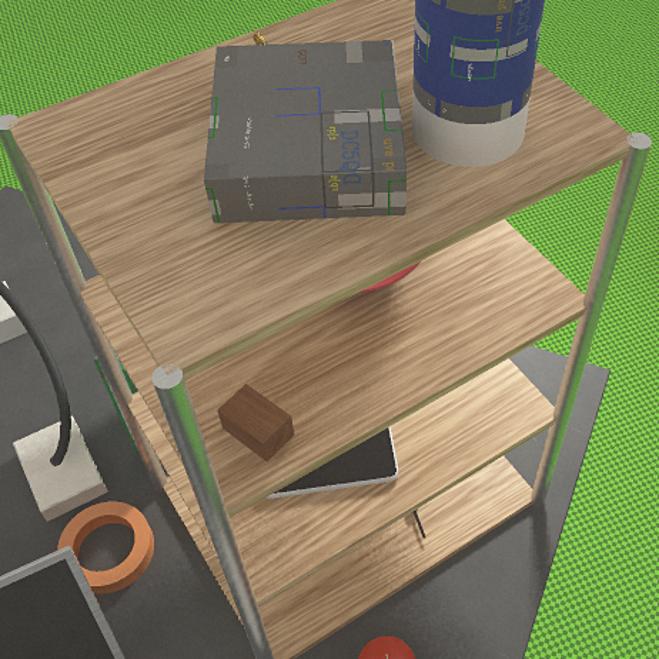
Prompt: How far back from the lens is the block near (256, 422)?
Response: 72.5 cm

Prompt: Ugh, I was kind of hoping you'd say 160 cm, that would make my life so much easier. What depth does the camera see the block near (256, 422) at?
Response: 72.5 cm

